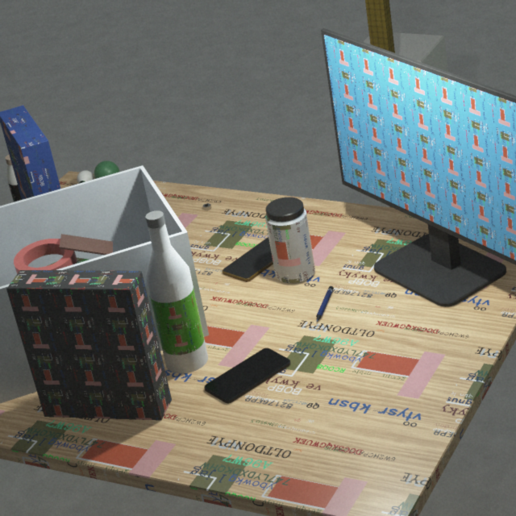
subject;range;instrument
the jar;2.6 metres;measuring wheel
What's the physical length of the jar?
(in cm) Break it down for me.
Distance ≈ 260.0 cm, as given
Opposite edges: (282, 197), (297, 283)
Apparent size = sqrt((297 - 282)^2 + (283 - 197)^2) = 87 px
Focal length ≈ 1380 px
True size = distance * apparent size / focal length = 260.0 * 87 / 1380 = 16.4 cm
